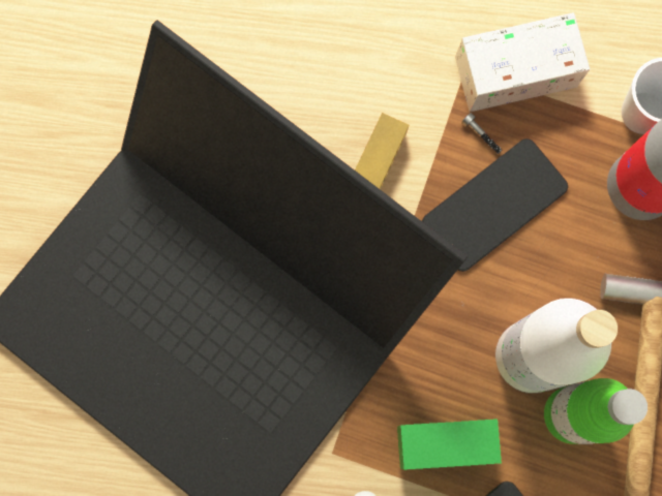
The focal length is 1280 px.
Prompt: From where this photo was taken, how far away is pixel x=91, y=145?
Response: Estimated at 1359 mm.

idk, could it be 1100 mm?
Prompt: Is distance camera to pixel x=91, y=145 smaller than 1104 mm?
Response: no

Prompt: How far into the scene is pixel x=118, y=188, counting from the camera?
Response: It's 1340 mm away.

